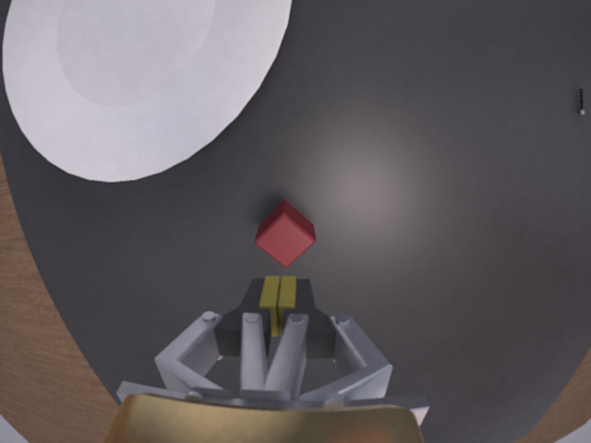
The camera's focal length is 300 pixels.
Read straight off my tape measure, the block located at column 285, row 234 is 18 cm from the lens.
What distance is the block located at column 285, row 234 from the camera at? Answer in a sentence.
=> The depth is 18 cm.
